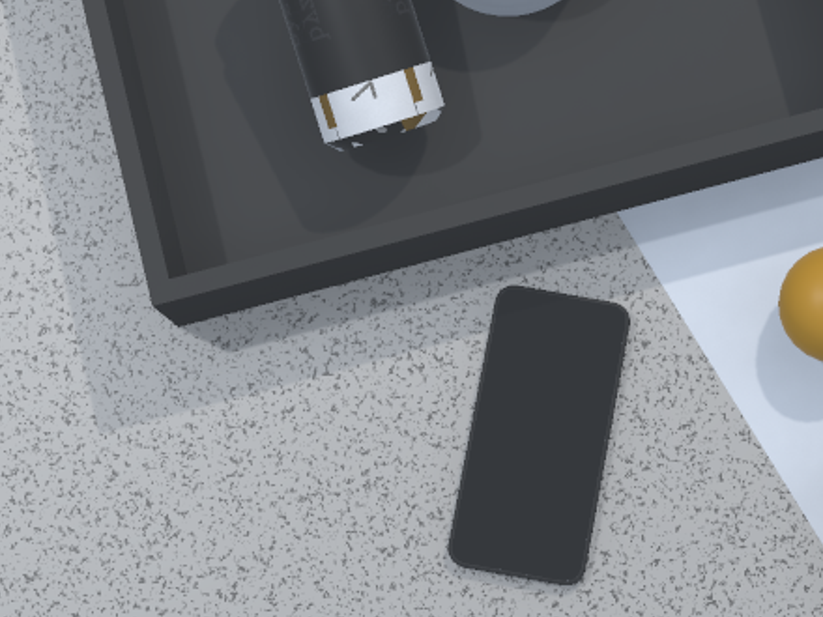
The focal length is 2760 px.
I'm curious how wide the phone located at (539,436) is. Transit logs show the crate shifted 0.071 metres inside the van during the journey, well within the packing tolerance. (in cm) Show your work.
Depth ~ 140.5 cm
Endpoints: (472, 422), (606, 447)
Size in pixels = sqrt((606 - 472)**2 + (447 - 422)**2) = 136 px
Real size = depth * size in pixels / focal length = 140.5 * 136 / 2760 = 6.9 cm
